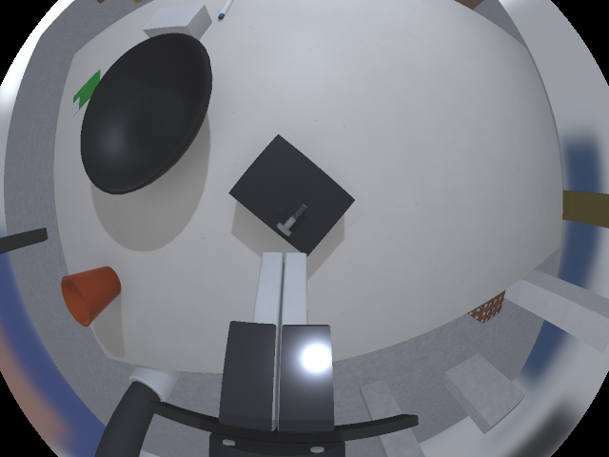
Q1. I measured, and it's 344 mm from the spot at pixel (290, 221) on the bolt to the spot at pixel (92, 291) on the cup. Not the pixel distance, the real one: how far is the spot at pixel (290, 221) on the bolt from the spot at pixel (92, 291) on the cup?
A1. 344 mm

